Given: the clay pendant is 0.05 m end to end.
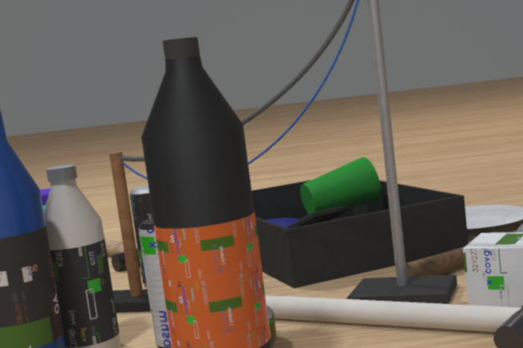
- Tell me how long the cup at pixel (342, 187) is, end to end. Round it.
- 0.12 m
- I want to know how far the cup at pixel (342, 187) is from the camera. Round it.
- 1.35 m
